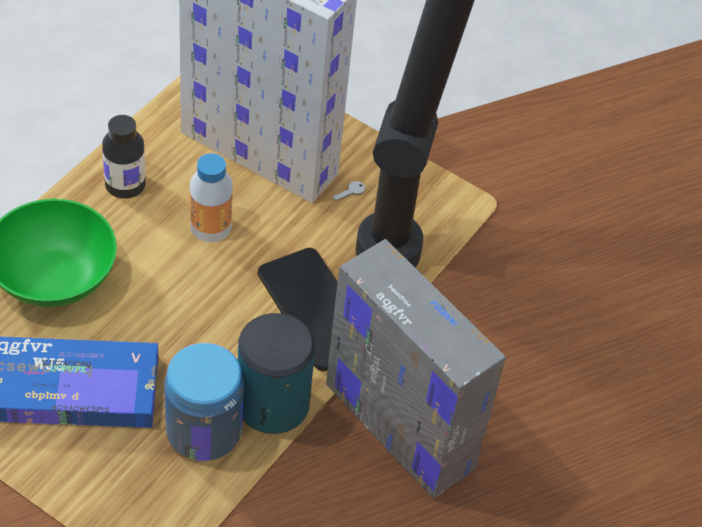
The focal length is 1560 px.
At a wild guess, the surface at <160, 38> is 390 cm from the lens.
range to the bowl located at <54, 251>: 166 cm
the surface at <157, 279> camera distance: 166 cm
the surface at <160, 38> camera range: 298 cm
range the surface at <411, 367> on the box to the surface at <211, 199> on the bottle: 34 cm
